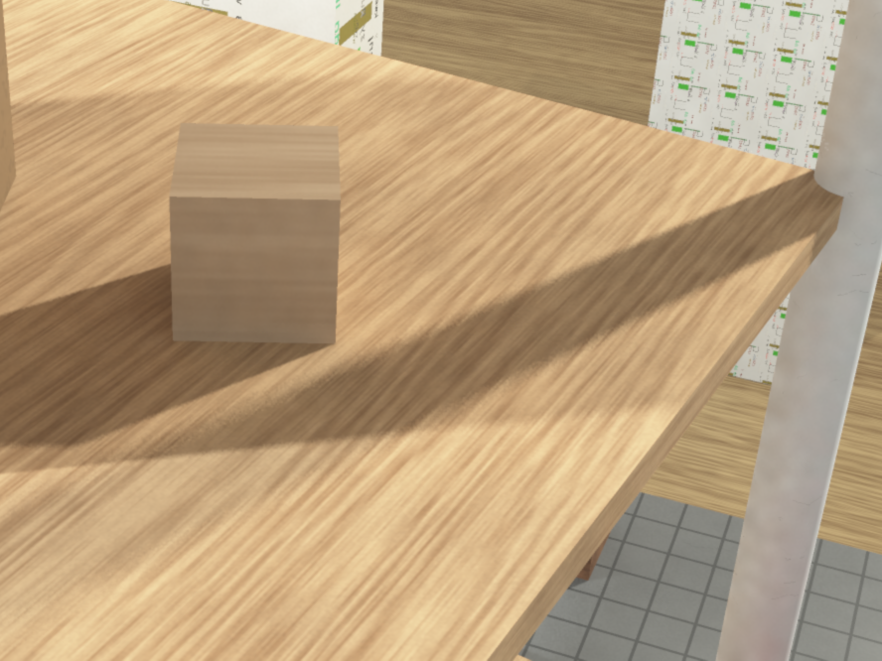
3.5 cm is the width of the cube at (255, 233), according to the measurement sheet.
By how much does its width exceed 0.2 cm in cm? 3.3 cm
